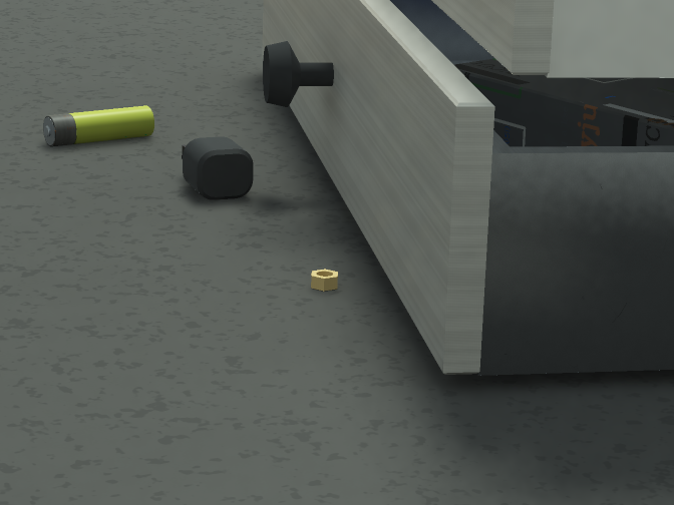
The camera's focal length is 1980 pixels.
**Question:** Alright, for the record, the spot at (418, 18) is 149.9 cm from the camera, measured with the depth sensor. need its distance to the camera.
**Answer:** 149.9 cm

